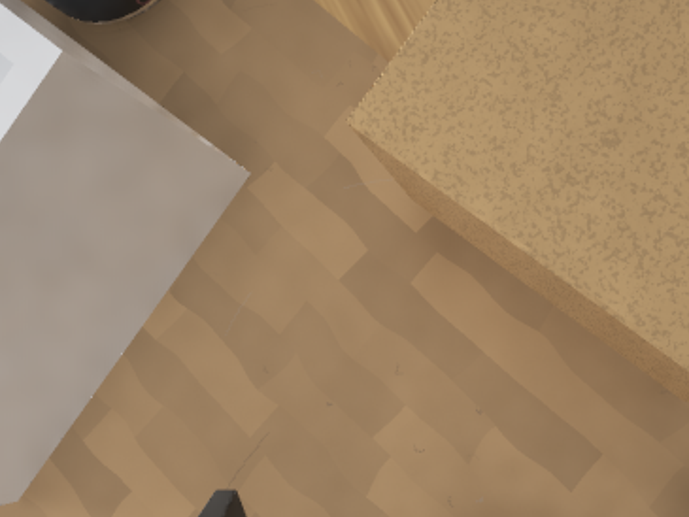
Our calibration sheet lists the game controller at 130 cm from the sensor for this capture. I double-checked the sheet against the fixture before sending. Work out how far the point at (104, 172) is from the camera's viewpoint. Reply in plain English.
Approximately 13 cm.
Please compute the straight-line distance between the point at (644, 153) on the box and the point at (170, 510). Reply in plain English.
Looks like 14.6 cm.
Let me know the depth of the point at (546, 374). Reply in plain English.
Its depth is about 11.4 cm.
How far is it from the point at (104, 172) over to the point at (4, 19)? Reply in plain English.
Straight line: 2.8 cm.
